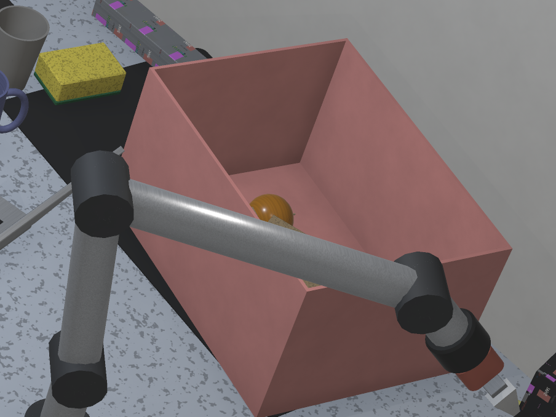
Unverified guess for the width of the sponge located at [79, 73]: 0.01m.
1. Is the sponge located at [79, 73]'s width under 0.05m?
No
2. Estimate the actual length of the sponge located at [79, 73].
0.11m
